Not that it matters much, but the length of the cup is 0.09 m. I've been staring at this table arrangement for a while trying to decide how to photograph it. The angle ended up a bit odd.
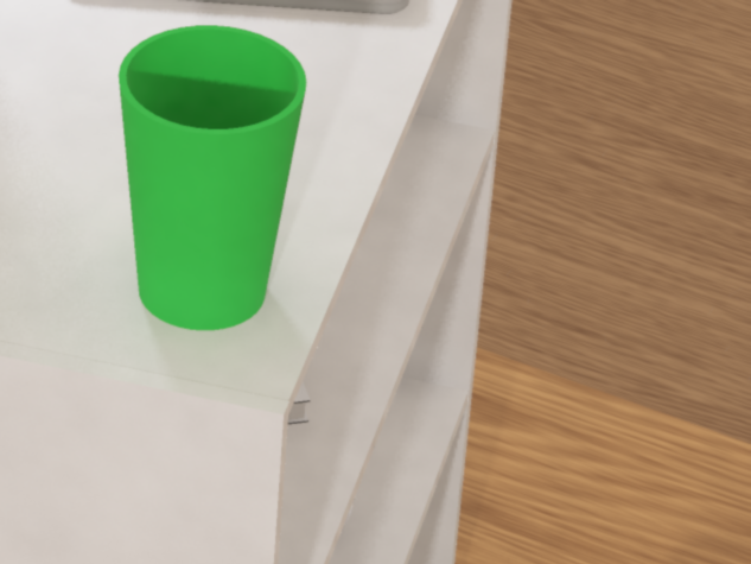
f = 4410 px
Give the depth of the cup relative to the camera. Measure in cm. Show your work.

Actual span ≈ 9.0 cm, as given
Opposite edges: (166, 322), (222, 26)
Span in pixels = √((222 − 166)² + (322 − 26)²) = 301 px
Distance from the camera = focal length × actual span / span in pixels = 4410 × 9.0 / 301 = 131.9 cm
